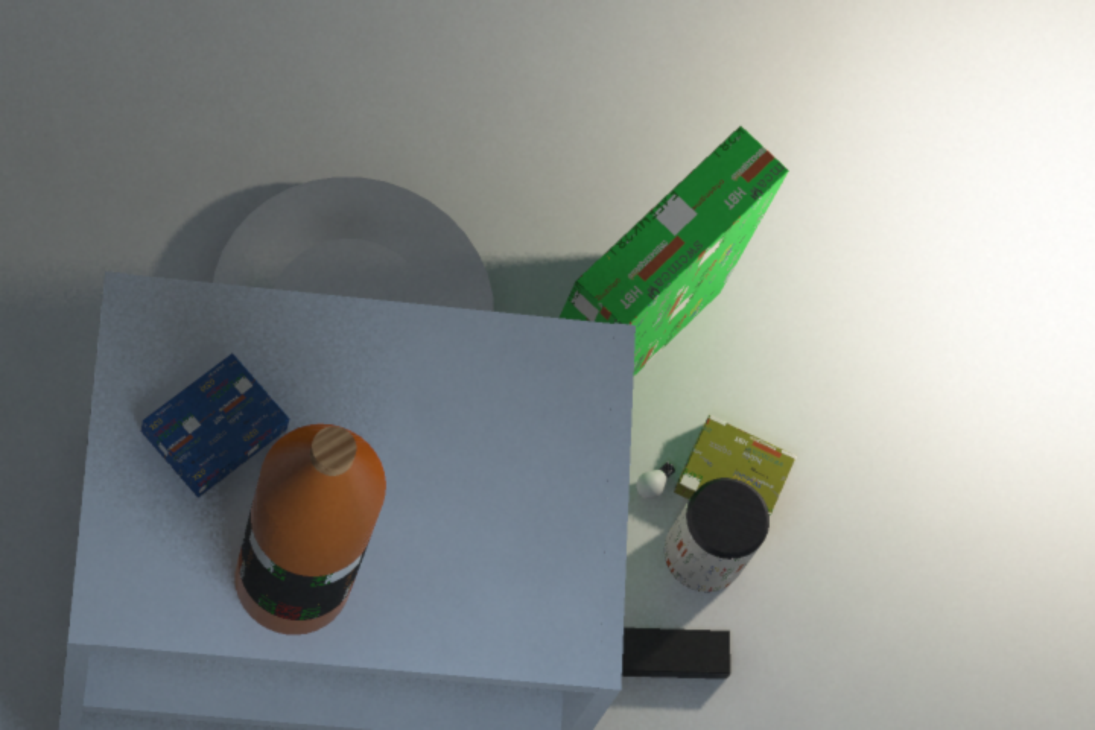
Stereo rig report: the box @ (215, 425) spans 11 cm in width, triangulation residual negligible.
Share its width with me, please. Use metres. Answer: 0.11 m
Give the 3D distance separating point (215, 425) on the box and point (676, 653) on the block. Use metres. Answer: approx. 0.7 m
